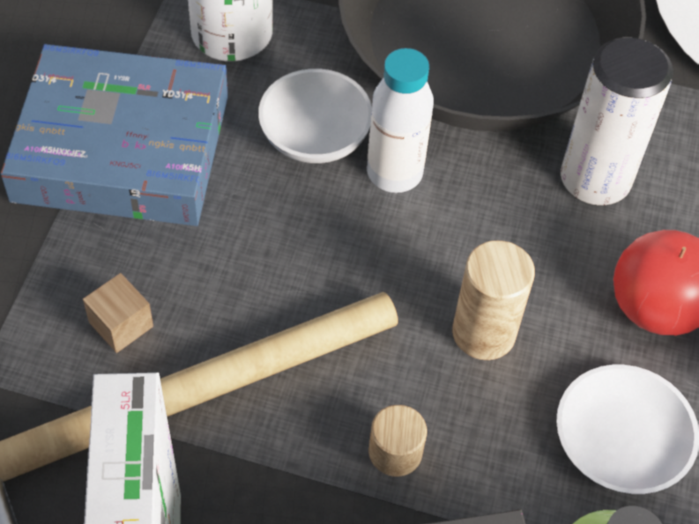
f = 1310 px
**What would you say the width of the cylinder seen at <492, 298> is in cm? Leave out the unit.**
4.2

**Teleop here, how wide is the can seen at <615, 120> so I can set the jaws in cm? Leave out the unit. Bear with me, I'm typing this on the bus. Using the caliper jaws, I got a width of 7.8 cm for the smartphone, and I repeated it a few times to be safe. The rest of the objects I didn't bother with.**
5.2

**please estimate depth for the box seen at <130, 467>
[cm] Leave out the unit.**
67.7

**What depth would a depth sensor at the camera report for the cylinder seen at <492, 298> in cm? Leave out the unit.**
83.7

